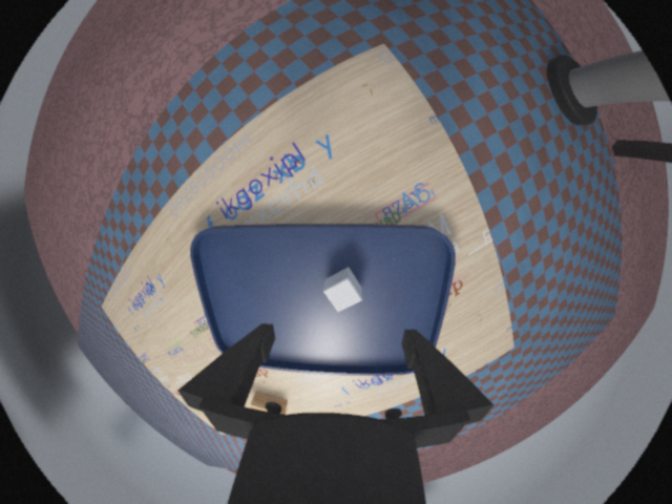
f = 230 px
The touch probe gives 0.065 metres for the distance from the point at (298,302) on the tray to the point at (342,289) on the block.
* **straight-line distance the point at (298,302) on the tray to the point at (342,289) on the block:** 0.065 metres.
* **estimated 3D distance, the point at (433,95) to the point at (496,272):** 0.204 metres.
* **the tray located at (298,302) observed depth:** 0.243 metres.
